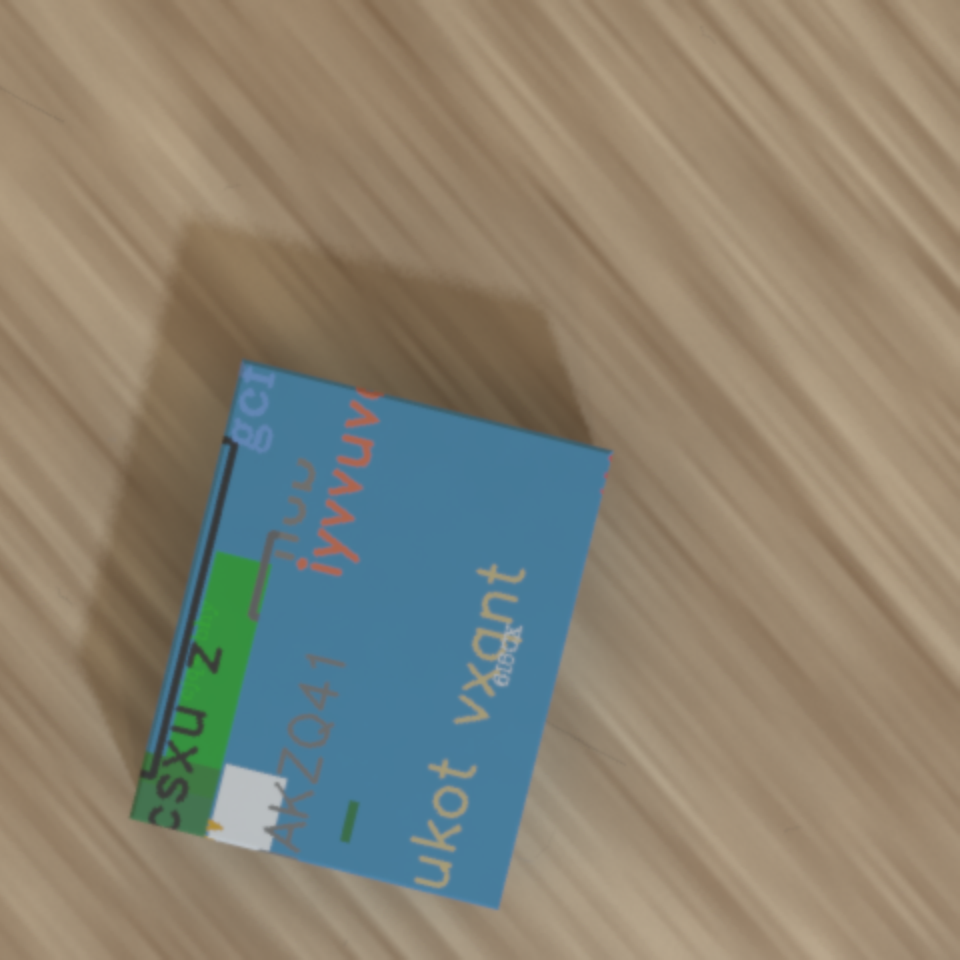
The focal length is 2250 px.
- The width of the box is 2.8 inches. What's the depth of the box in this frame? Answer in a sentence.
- Relative to the camera, the box sits at a depth of 16.7 inches.
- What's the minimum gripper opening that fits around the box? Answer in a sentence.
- The span of the box from edge to edge is 2.8 inches.
